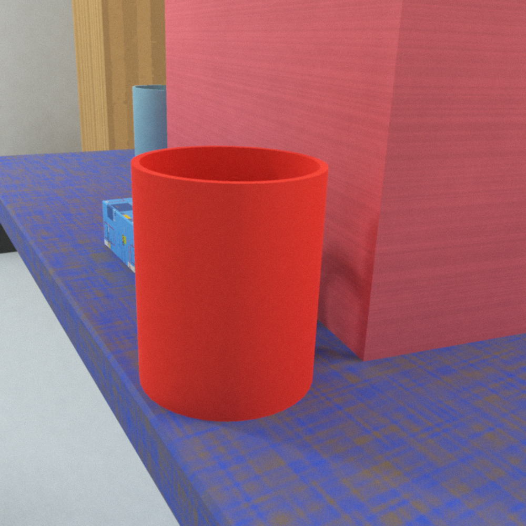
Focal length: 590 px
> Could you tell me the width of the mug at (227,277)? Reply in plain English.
6.9 cm or so.
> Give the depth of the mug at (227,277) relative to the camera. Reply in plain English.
Estimated at 20 cm.
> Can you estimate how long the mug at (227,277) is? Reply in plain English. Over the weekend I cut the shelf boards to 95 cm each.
About 11.4 cm, I think.
